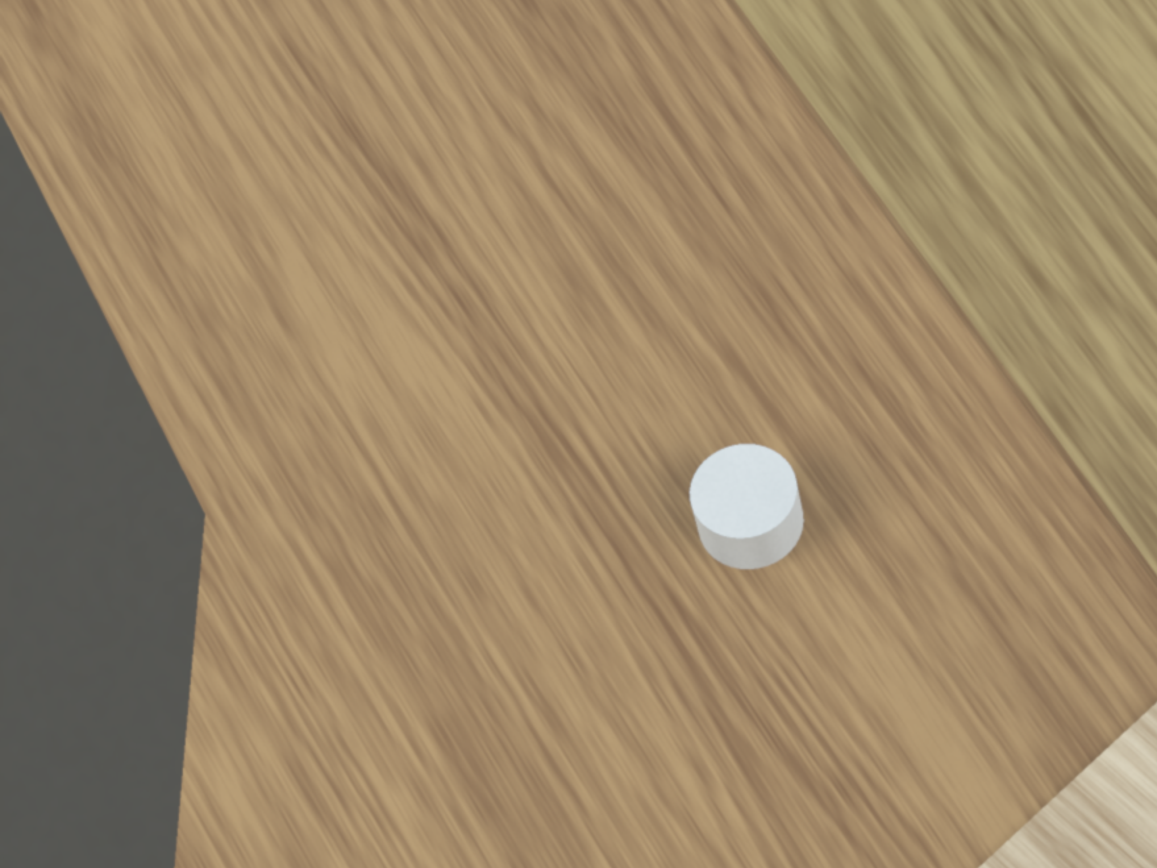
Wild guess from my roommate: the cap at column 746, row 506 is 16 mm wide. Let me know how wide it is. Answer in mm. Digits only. 19
